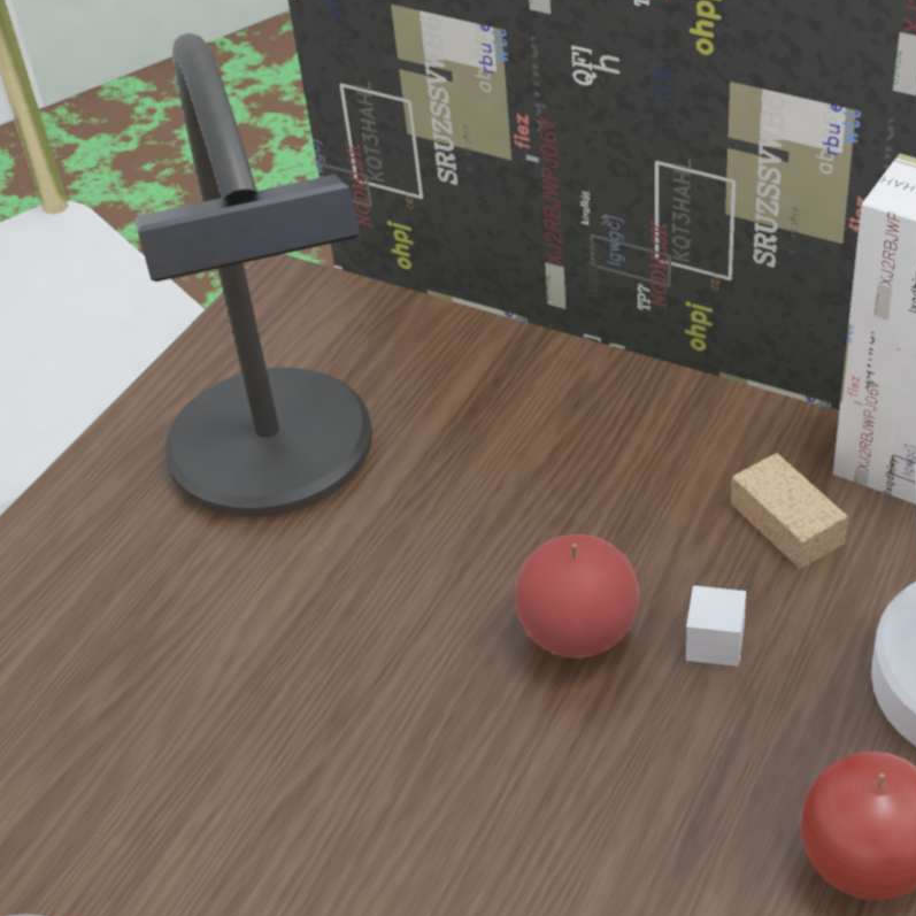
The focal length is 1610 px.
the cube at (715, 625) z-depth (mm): 932
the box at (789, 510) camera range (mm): 1006
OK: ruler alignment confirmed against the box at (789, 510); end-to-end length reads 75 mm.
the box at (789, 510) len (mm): 75
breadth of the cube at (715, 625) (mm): 32
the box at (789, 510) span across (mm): 44
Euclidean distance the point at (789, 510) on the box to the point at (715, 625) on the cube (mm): 108
